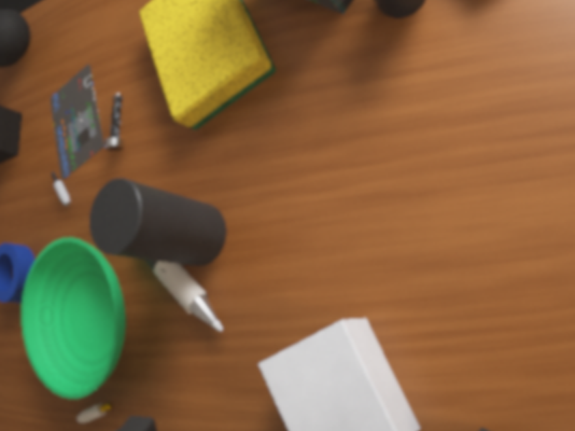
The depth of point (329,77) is 0.329 meters.
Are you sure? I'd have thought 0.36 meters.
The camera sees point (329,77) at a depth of 0.329 meters.
